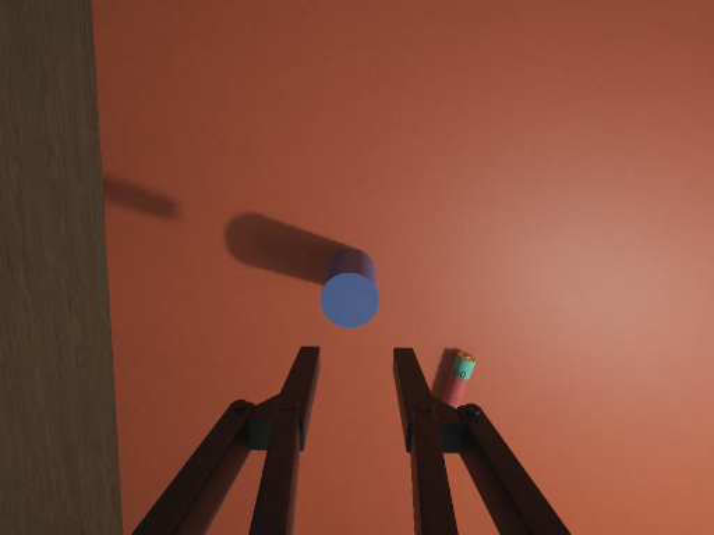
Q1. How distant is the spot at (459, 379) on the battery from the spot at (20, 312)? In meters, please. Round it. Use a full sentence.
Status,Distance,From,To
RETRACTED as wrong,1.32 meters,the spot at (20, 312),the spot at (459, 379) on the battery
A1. The direct distance between the spot at (459, 379) on the battery and the spot at (20, 312) works out to 1.31 meters.

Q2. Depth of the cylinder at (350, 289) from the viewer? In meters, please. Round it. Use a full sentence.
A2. In camera coordinates, the cylinder at (350, 289) has a depth of 0.2 meters.

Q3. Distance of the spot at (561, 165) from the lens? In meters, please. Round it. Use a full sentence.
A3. The distance from the camera to the spot at (561, 165) is 0.24 meters.

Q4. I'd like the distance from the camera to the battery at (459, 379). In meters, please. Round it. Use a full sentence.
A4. The distance between the lens and the battery at (459, 379) is 0.27 meters.

